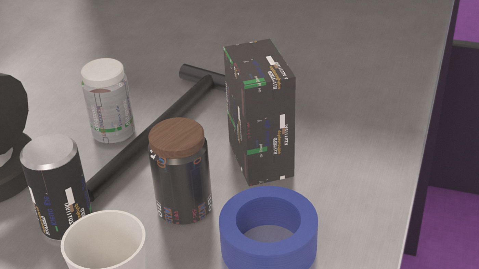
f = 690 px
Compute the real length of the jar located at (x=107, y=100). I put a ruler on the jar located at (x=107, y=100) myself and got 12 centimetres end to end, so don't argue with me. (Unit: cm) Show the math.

Physical span ≈ 12.0 cm, as given
No estimate is needed, so the answer is 12.0 cm.
